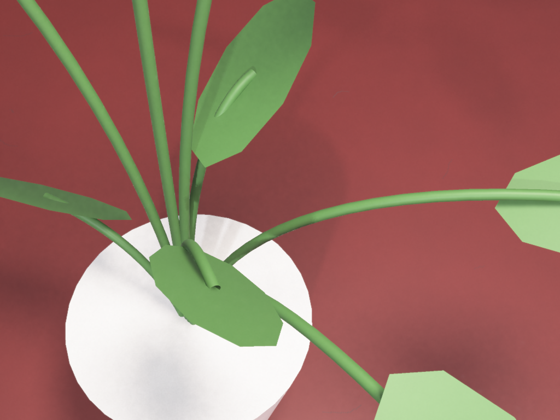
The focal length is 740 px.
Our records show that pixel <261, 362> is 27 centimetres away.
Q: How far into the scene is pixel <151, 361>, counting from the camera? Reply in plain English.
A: Relative to the camera, pixel <151, 361> sits at a depth of 26.9 centimetres.
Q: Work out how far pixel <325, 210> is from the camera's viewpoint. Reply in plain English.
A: The camera sees pixel <325, 210> at a depth of 20.9 centimetres.
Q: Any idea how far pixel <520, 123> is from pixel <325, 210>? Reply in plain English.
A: The 3D distance between pixel <520, 123> and pixel <325, 210> comes to 27.7 centimetres.
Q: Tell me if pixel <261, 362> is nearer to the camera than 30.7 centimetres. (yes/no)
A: yes
